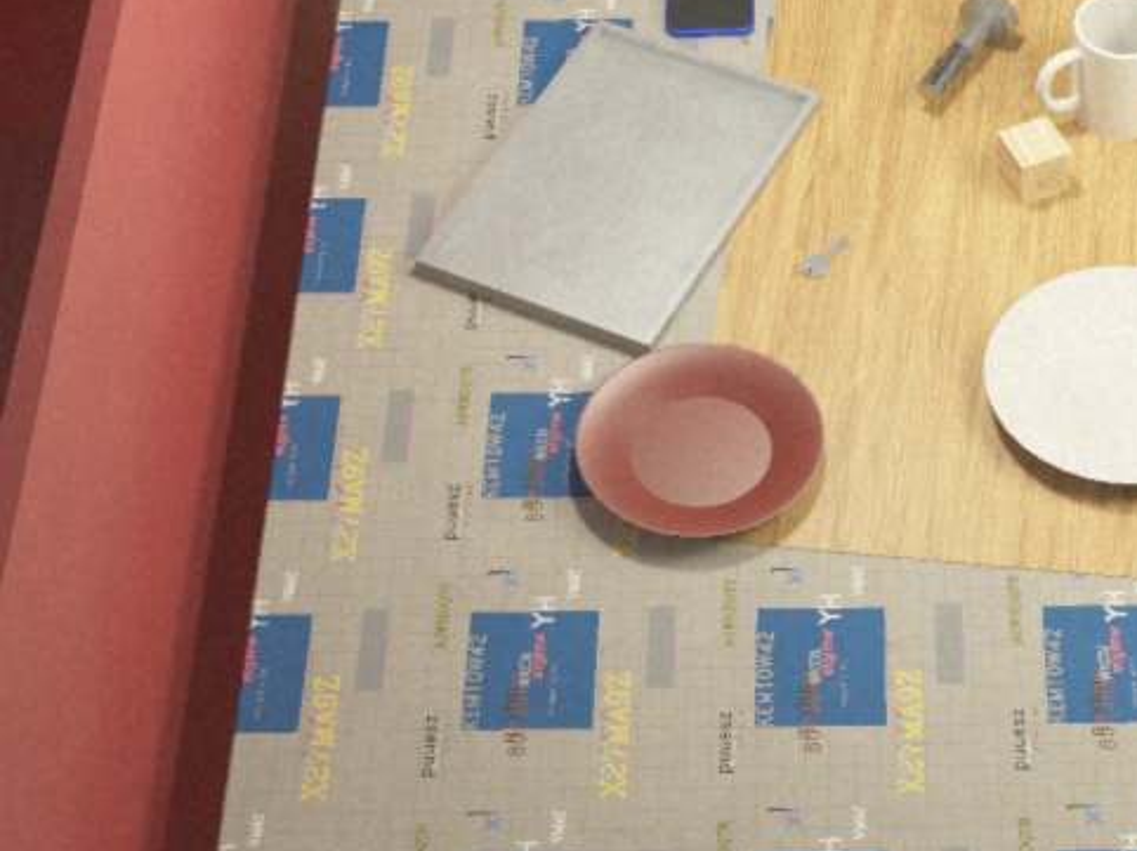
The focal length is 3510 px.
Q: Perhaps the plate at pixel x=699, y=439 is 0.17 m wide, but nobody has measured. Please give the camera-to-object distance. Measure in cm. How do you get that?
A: Physical size ≈ 17.7 cm
Endpoints: (576, 439), (824, 439)
Apparent size = 824 - 576 = 248 px
Distance = focal length * physical size / apparent size = 3510 * 17.7 / 248 = 250.5 cm
